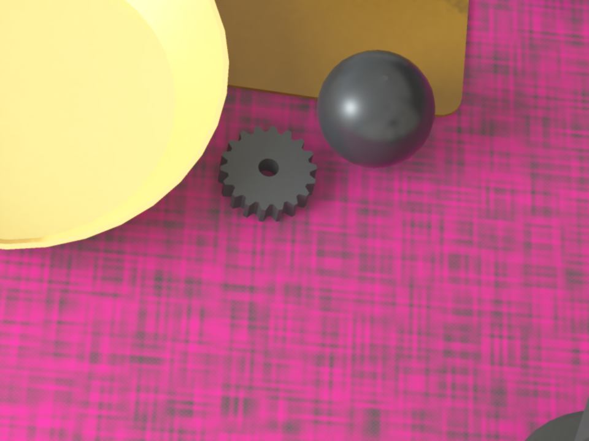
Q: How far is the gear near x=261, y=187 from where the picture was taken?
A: About 118.8cm.
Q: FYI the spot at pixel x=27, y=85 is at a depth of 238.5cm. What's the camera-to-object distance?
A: 238.5cm.
